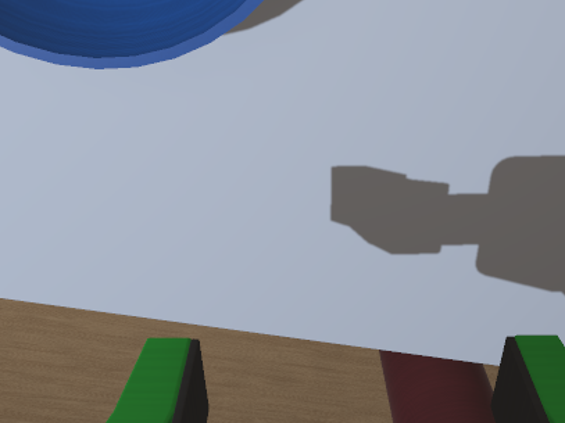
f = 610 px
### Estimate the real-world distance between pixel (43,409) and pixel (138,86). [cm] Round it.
161 cm

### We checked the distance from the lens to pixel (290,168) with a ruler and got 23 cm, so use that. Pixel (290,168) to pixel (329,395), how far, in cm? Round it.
146 cm

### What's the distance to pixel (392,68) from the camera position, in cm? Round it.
21 cm

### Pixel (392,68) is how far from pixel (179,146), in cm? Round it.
8 cm

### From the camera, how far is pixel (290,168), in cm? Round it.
23 cm

